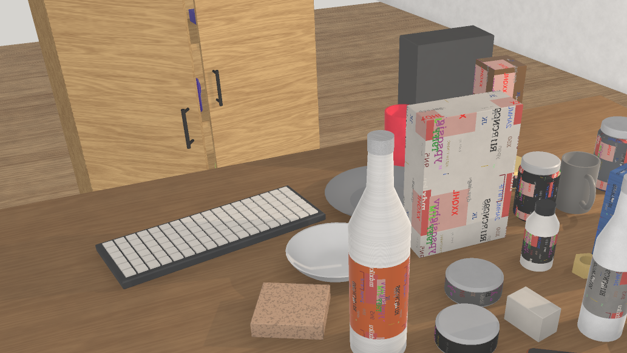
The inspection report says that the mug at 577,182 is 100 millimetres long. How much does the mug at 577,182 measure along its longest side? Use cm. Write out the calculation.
Real size ≈ 10.0 cm, as given
So the length is 10.0 cm.
